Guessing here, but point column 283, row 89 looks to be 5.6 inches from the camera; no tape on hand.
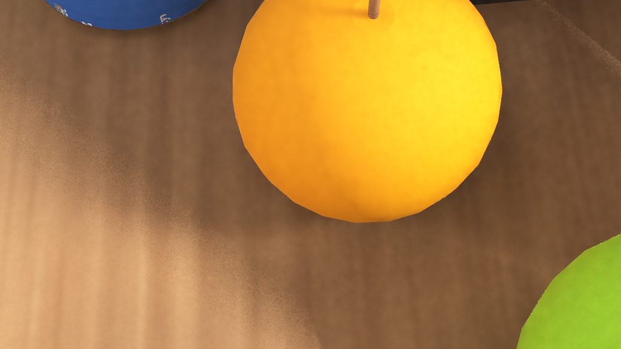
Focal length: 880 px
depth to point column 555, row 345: 6.8 inches
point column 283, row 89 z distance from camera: 7.8 inches
